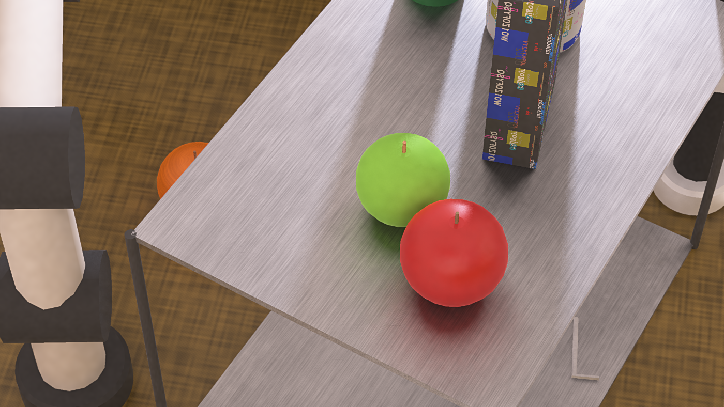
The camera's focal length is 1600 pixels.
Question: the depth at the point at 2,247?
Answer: I'd estimate 148 centimetres.

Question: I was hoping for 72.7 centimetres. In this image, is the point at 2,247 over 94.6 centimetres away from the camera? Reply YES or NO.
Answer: YES

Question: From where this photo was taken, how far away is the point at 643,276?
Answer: It's about 145.7 centimetres away.

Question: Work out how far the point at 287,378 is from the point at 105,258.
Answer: I'd say 20.5 centimetres.

